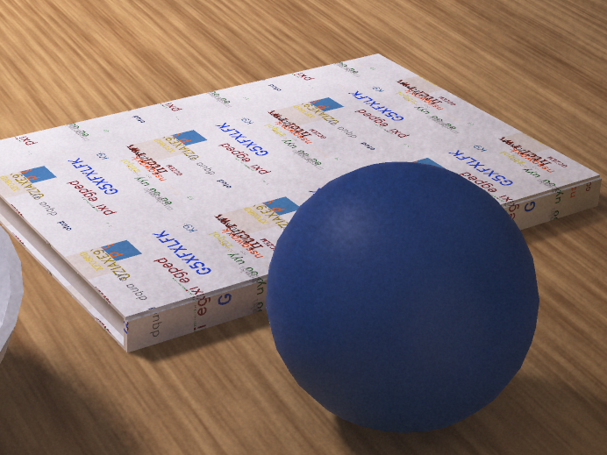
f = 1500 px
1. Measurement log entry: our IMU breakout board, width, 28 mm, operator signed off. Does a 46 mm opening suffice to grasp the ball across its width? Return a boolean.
false
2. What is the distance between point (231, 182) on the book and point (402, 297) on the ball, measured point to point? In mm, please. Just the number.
143
